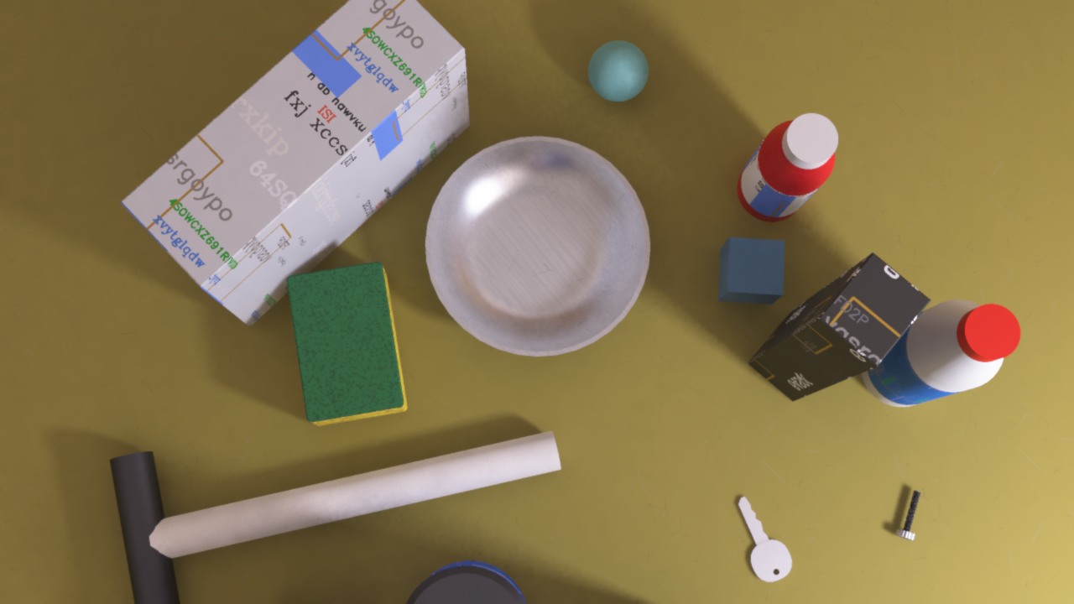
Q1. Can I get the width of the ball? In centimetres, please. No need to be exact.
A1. In reality, the ball is 4 centimetres wide.

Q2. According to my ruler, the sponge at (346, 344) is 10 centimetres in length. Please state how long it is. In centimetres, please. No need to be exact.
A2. Along its longest axis, the sponge at (346, 344) measures 10 centimetres.

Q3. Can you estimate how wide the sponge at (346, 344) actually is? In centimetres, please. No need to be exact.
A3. The sponge at (346, 344) has a width of 6 centimetres.

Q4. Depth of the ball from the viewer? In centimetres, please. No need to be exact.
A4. The depth of the ball is 90 centimetres.

